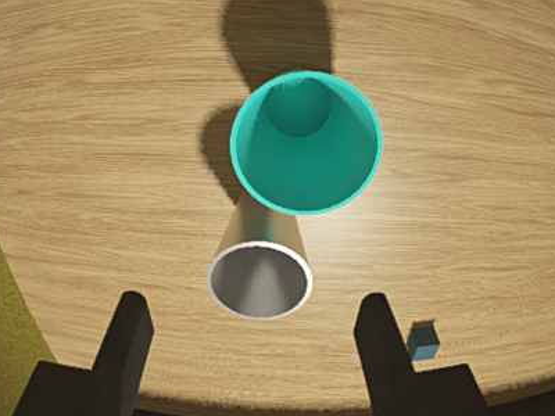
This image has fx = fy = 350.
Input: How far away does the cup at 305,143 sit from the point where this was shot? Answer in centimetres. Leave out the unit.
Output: 29.3
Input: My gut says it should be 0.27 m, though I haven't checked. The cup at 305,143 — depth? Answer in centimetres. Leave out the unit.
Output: 29.3
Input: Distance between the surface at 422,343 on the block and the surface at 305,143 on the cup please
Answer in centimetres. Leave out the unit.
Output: 30.7
